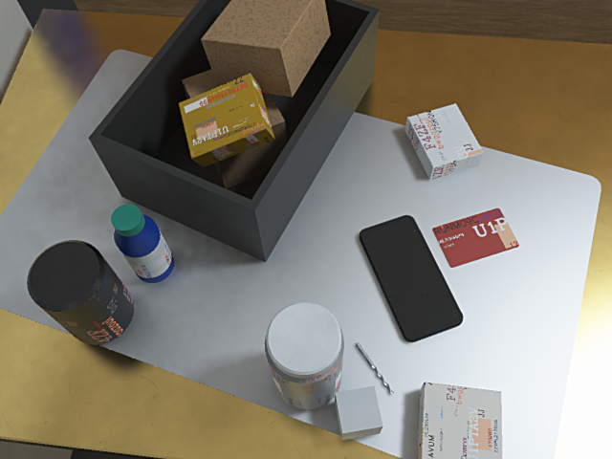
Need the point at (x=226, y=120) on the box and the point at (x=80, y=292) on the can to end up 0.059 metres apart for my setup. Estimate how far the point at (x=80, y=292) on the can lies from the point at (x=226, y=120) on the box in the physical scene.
around 0.224 metres

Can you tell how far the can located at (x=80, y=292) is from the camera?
around 0.575 metres

